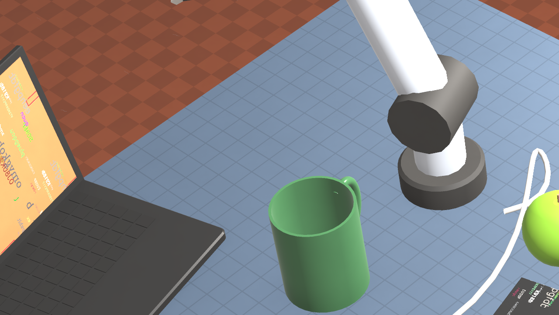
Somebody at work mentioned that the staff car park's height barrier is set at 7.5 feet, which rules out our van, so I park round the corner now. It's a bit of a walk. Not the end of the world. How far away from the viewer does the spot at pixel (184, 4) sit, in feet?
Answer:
approximately 12.8 feet
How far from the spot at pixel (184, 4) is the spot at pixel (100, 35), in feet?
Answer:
approximately 0.6 feet
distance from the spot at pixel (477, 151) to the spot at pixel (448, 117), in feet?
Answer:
approximately 0.4 feet
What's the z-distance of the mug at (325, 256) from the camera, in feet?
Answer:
approximately 6.7 feet
